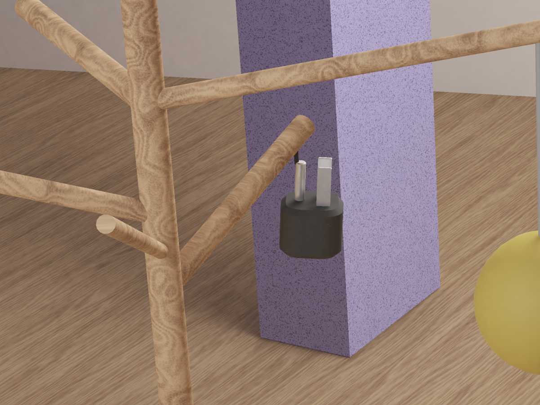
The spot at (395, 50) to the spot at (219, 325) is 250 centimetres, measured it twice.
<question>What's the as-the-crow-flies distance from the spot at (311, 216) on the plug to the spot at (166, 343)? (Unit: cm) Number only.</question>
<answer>9.8</answer>
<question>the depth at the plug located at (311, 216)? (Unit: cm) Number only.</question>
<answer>88.7</answer>
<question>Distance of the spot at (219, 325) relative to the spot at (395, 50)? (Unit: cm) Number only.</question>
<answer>250</answer>
